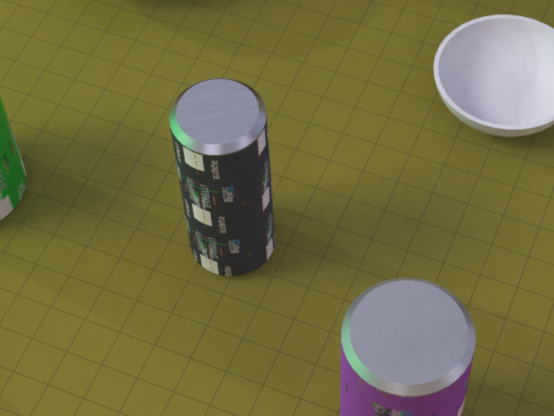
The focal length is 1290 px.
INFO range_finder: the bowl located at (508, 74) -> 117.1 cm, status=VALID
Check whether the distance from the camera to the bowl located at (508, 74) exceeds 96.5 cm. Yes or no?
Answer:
yes
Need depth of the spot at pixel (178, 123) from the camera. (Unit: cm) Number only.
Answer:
93.3
